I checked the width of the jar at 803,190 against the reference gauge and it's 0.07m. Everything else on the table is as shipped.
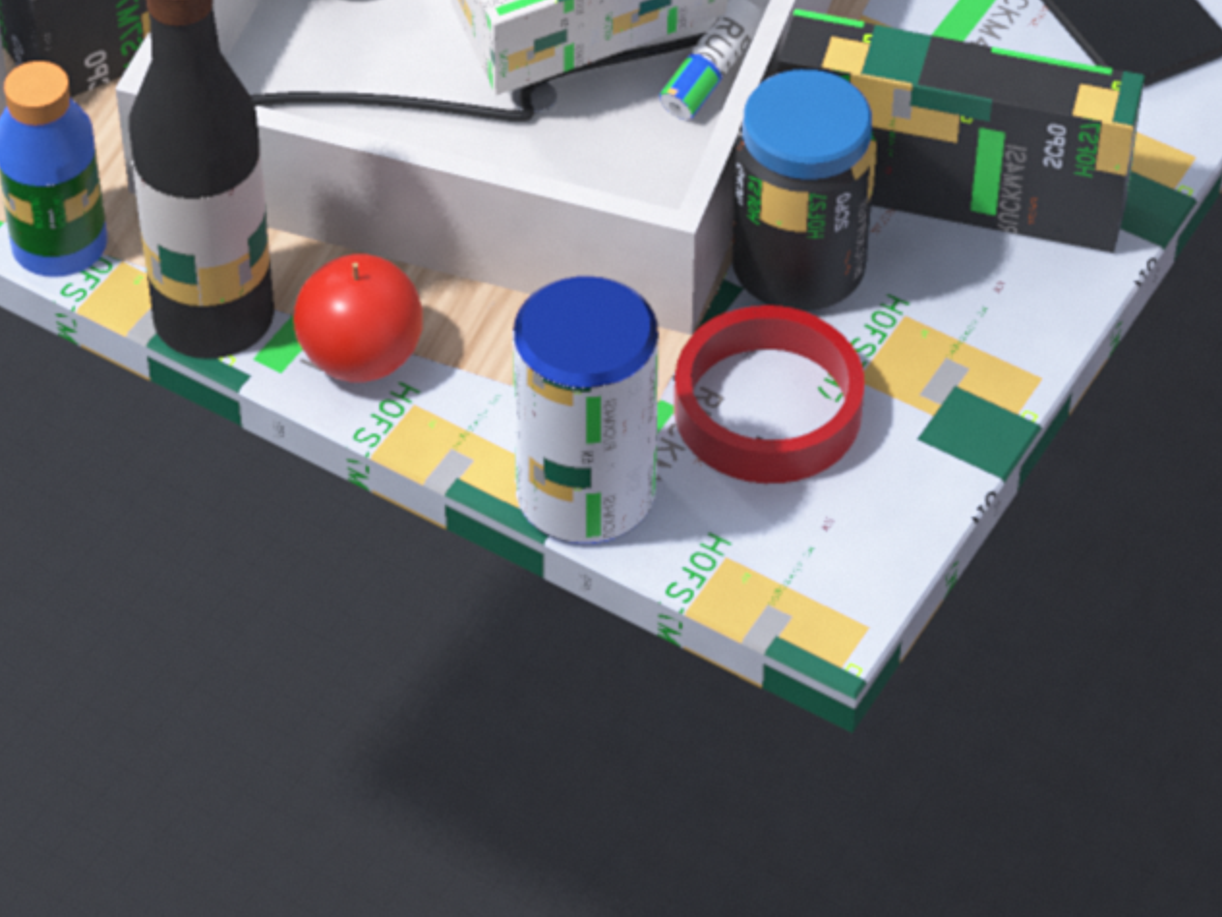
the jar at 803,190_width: 0.07m.
